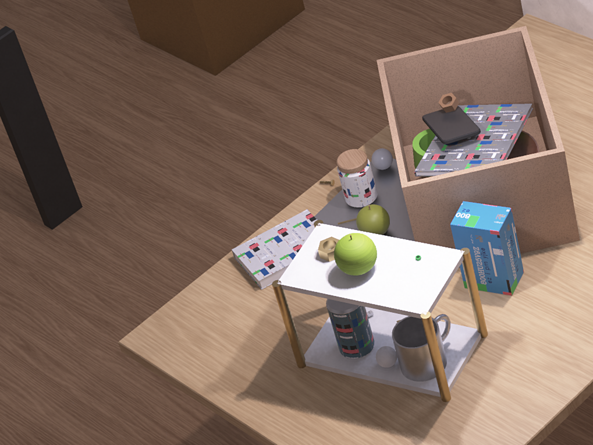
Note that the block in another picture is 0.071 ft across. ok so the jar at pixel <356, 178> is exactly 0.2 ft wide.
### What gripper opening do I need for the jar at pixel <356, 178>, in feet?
0.2 ft

